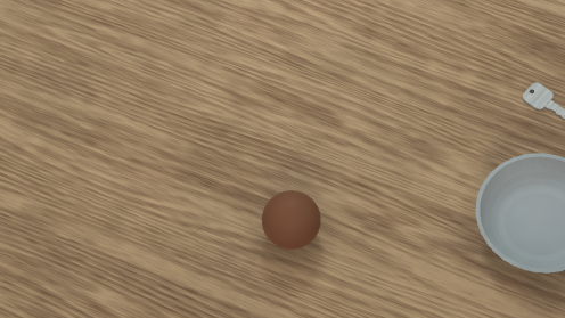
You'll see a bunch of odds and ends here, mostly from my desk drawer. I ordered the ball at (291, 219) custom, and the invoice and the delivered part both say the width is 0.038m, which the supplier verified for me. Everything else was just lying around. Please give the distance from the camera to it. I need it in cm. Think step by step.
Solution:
True size ≈ 3.8 cm (given)
Edge pixels: (262, 219), (320, 219)
Apparent size = 320 - 262 = 58 px
Focal length ≈ 1640 px
Distance from the camera = focal length * true size / apparent size = 1640 * 3.8 / 58 = 107.4 cm
